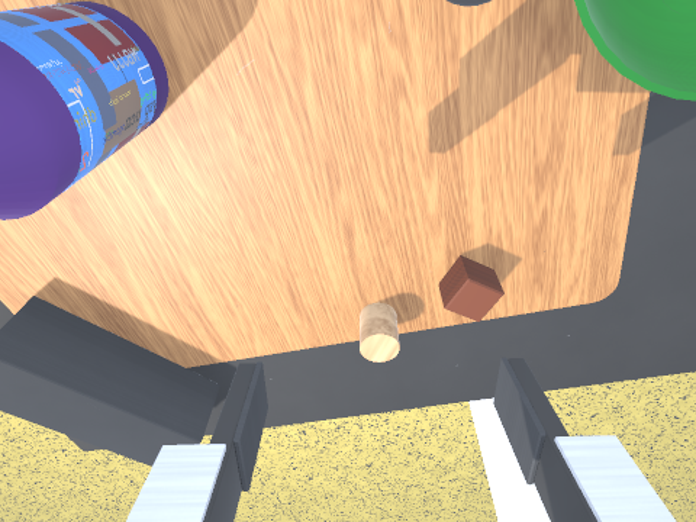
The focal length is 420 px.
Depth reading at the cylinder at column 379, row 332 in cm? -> It's 26.2 cm away.
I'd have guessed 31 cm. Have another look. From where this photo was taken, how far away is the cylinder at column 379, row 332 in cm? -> Around 26.2 cm.
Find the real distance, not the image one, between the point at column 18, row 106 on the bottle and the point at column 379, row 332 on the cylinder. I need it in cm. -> Looks like 20 cm.
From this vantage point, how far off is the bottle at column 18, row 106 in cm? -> I'd estimate 12.2 cm.
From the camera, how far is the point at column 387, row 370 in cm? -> I'd estimate 32.5 cm.
